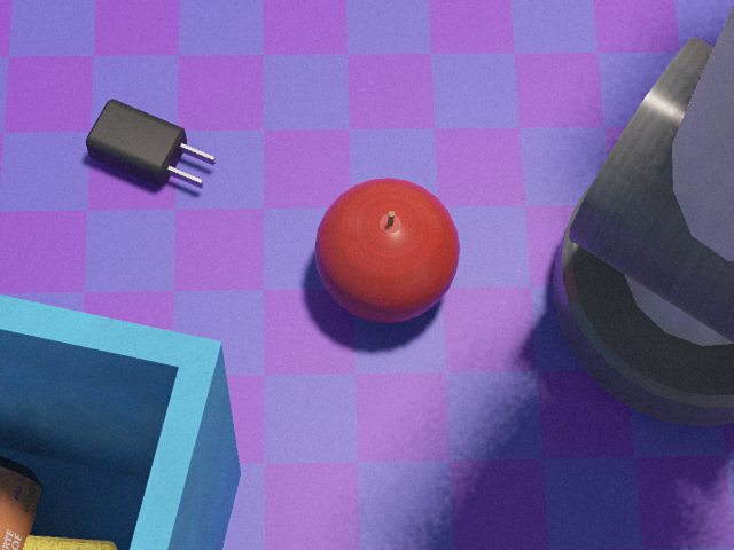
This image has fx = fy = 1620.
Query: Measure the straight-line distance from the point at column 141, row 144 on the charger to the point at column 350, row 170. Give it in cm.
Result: 9.6 cm
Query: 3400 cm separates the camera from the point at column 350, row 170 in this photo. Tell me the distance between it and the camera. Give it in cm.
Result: 3400 cm can't be right. It looks like about 74.7 cm.
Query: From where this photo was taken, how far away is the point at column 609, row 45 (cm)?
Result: 77.6 cm
